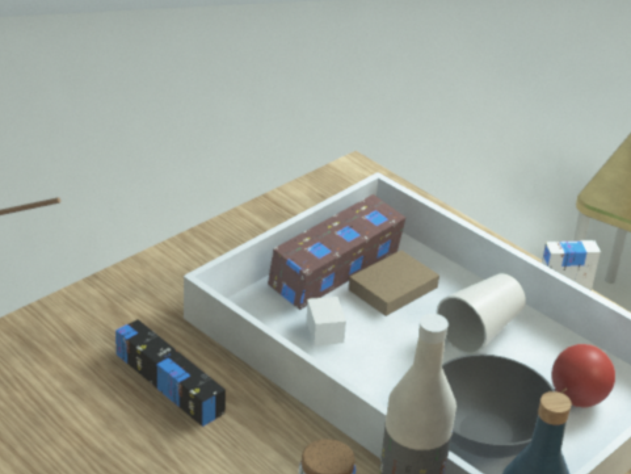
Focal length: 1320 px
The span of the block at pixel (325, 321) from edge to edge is 0.05 m.
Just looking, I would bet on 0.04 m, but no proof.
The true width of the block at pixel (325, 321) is 0.05 m.
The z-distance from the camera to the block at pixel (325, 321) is 1.81 m.
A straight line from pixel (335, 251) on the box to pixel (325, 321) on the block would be 0.12 m long.
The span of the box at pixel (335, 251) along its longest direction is 0.22 m.
